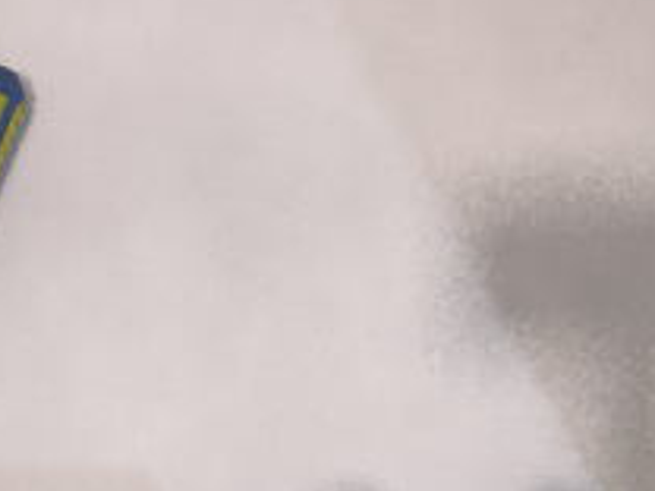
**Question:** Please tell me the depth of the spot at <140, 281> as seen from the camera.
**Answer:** around 255 mm

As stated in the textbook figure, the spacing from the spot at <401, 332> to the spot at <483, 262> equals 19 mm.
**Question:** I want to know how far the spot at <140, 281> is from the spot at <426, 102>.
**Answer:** around 61 mm

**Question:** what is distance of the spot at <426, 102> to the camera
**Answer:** around 247 mm

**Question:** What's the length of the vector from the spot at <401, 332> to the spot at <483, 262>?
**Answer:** 19 mm

